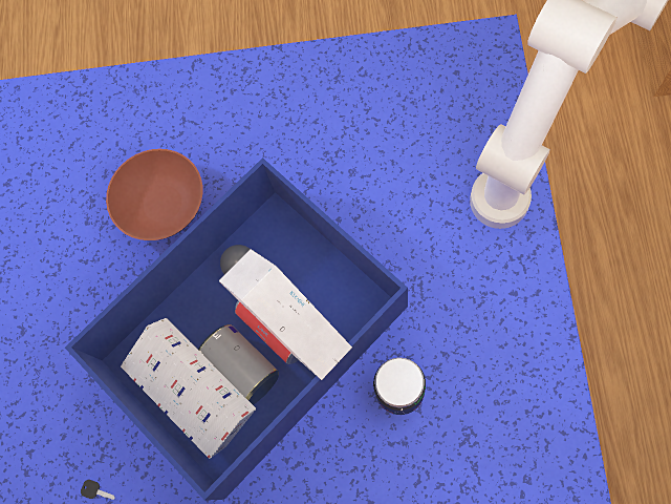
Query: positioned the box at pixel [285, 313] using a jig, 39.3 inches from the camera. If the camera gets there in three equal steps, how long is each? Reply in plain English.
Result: That would be 13.1 inches.
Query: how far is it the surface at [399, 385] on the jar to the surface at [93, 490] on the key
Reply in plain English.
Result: Straight line: 19.4 inches.
